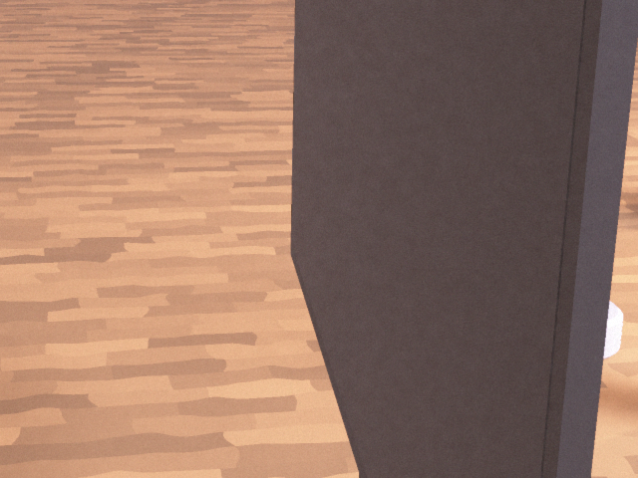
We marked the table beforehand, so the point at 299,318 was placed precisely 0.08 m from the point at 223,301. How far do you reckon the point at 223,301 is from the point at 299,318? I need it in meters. 0.08 m
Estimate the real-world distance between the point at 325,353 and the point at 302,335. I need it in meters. 0.388 m
